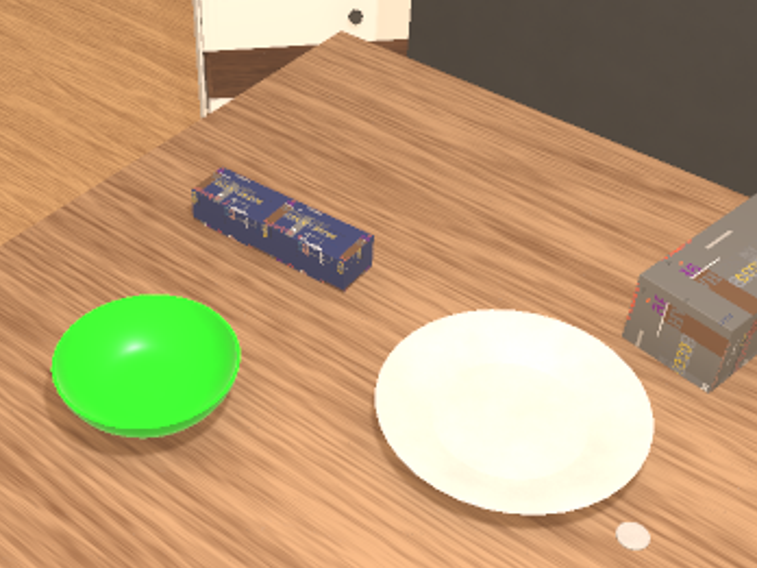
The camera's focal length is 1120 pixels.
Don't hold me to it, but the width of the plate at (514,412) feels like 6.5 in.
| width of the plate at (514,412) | 8.7 in |
